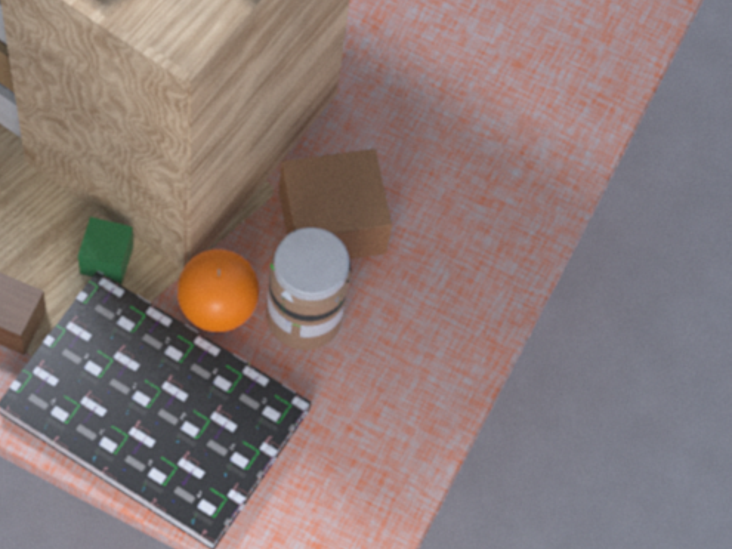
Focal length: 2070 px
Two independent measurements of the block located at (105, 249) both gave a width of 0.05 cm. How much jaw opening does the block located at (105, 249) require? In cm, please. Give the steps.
0.05 cm can't be right, so I'll go by the picture.
Depth ≈ 199.6 cm
Opposite edges: (82, 244), (129, 256)
Apparent size = √((129 − 82)² + (256 − 244)²) = 49 px
Real size = depth × apparent size ÷ focal length = 199.6 × 49 ÷ 2070 = 4.7 cm
